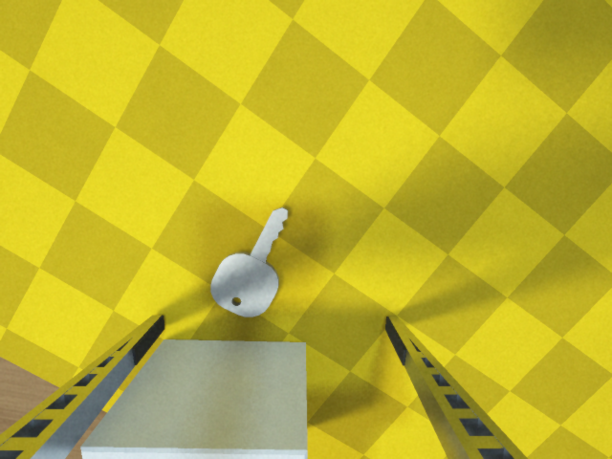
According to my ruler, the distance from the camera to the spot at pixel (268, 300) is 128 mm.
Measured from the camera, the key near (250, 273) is 125 mm away.
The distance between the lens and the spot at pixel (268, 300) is 128 mm.
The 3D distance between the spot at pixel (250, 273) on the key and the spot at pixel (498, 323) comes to 113 mm.
